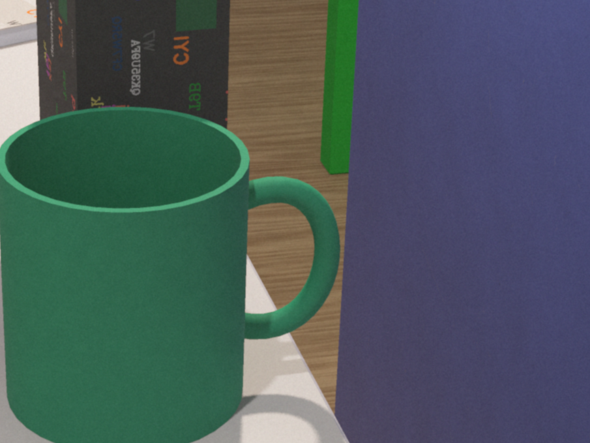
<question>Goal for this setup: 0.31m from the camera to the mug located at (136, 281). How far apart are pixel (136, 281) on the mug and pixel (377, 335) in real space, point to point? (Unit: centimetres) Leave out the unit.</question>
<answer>92.4</answer>
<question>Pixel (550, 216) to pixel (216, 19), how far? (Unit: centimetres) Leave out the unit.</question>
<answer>48.4</answer>
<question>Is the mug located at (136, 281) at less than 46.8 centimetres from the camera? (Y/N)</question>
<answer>N.</answer>
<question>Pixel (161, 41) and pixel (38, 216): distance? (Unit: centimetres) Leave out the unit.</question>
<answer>12.2</answer>
